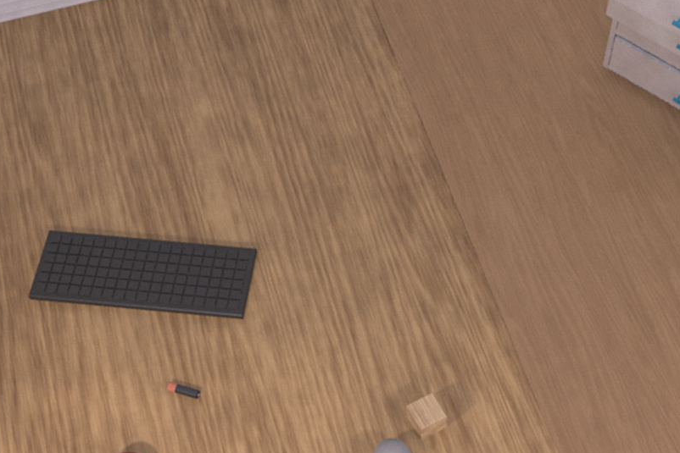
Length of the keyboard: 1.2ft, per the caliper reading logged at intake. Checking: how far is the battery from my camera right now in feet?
6
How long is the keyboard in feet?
1.2
